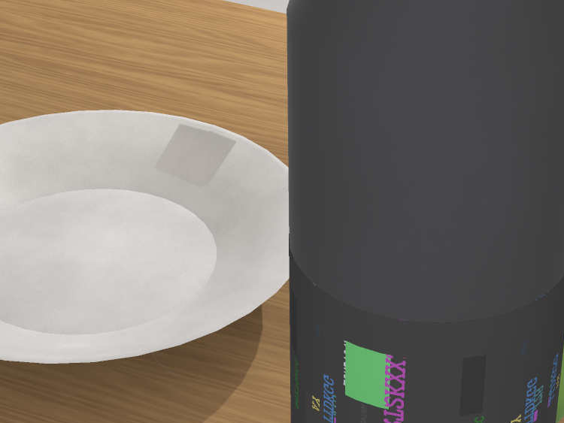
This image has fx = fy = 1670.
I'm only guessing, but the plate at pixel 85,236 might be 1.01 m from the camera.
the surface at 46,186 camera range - 0.82 m
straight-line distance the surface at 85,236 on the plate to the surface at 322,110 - 0.35 m
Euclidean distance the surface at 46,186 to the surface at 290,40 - 0.37 m
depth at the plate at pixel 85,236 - 0.79 m
